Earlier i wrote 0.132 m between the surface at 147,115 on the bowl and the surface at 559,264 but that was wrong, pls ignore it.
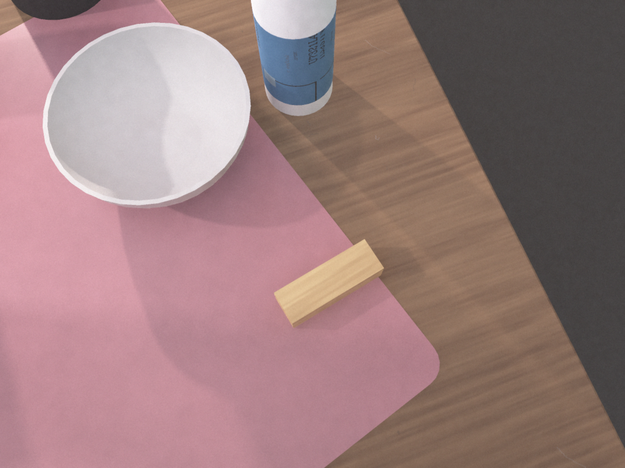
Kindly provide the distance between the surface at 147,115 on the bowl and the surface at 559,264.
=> 0.926 m
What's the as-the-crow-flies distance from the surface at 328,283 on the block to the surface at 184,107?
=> 0.175 m
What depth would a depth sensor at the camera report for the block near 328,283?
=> 0.353 m
